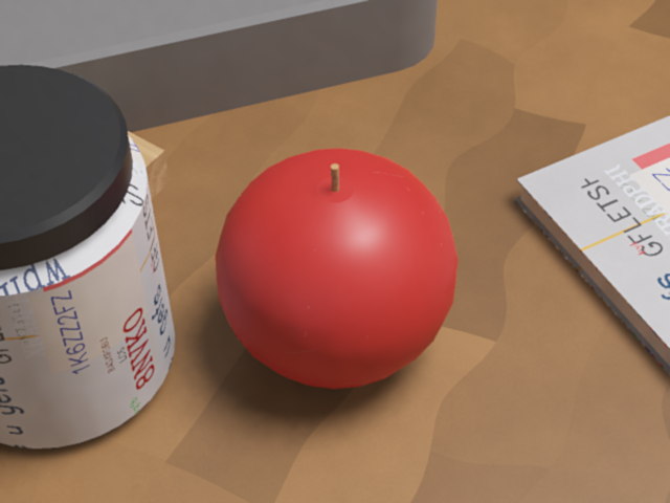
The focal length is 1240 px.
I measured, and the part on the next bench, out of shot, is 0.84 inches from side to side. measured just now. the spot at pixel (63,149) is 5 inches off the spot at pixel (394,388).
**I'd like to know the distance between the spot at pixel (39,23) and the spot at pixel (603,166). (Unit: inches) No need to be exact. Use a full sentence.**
The segment joining the spot at pixel (39,23) and the spot at pixel (603,166) has a length of 9 inches.

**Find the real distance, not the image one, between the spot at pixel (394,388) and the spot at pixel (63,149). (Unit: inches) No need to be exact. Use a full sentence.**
The 3D distance between the spot at pixel (394,388) and the spot at pixel (63,149) comes to 5 inches.

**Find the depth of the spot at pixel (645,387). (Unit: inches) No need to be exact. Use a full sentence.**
The distance from the camera to the spot at pixel (645,387) is 15 inches.

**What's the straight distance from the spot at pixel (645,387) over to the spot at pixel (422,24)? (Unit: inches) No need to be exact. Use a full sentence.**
The segment joining the spot at pixel (645,387) and the spot at pixel (422,24) has a length of 7 inches.

